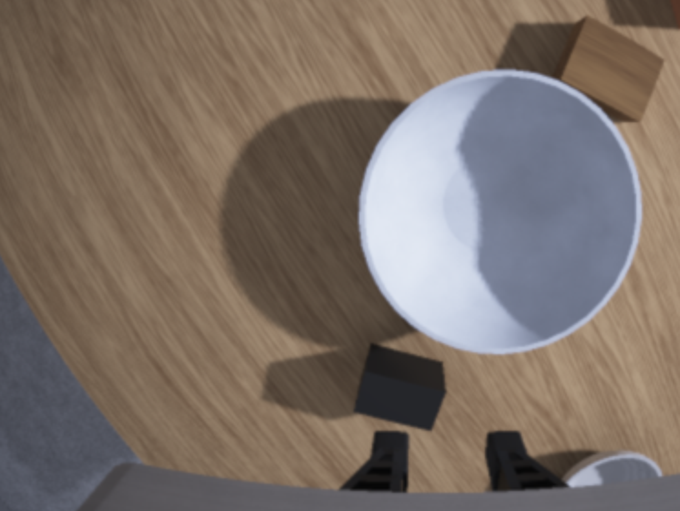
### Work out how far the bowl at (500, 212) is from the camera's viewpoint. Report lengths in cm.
~27.9 centimetres

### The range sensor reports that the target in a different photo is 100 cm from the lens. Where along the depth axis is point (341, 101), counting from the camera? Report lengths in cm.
~28 centimetres

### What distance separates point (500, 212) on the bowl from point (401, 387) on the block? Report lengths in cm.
~12 centimetres

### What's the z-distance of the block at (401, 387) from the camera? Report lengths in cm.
~27.8 centimetres

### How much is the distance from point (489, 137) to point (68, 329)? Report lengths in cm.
~34.7 centimetres

